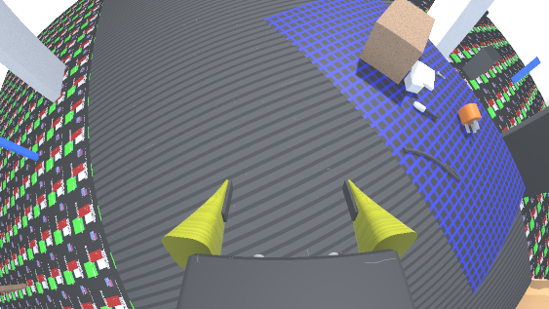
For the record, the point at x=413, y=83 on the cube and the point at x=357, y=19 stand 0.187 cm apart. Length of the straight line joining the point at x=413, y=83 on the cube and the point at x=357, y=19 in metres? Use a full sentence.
It looks closer to 0.187 m, so I'd double-check that 0.187 cm.
